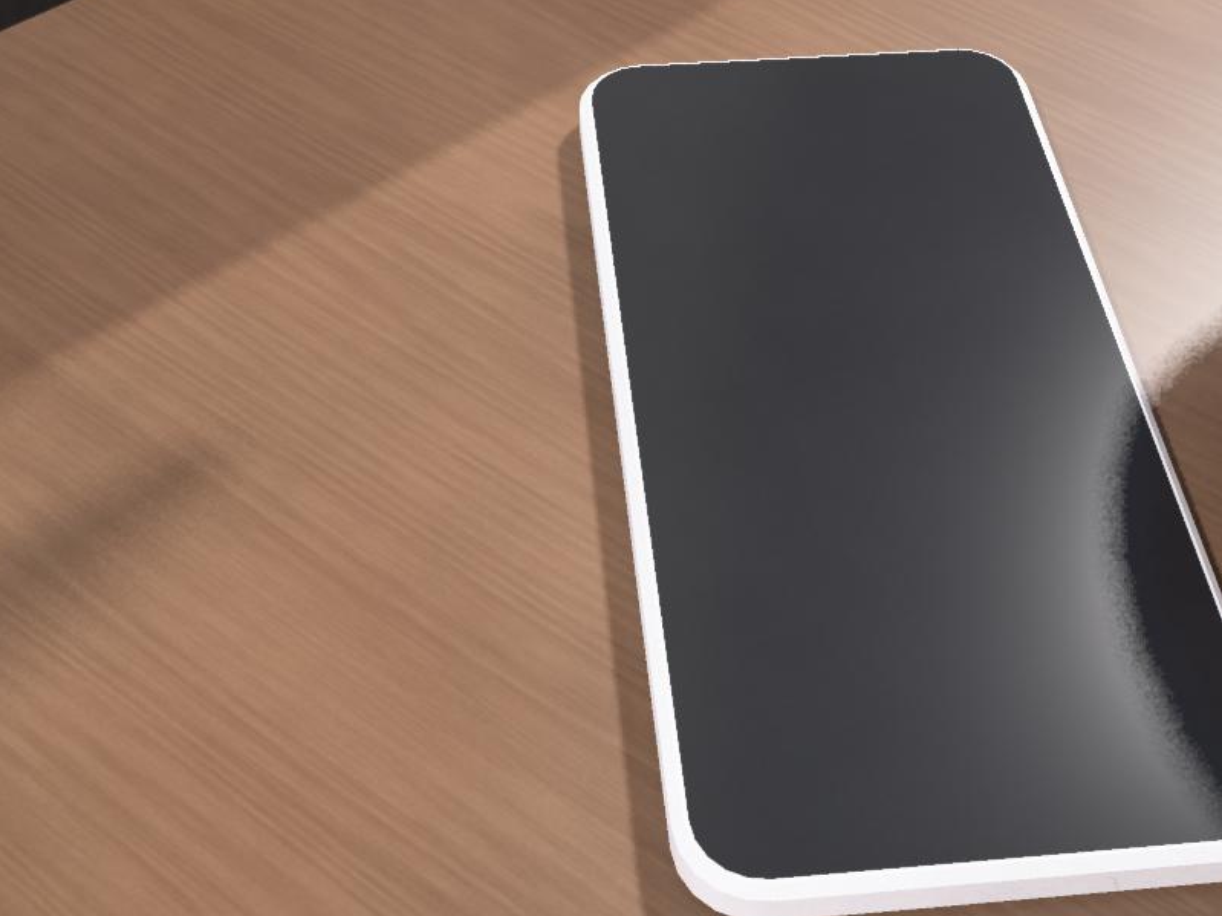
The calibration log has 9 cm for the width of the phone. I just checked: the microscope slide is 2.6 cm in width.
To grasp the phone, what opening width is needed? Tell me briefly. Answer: 9 cm, as you mentioned.
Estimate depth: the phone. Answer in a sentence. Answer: That's 30 cm.
